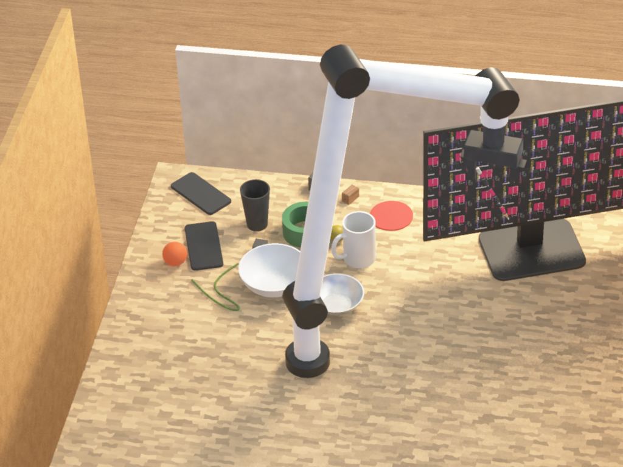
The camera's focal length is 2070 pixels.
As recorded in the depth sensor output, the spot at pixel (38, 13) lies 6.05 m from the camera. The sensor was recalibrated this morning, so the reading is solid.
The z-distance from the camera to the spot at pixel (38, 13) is 6.05 m.
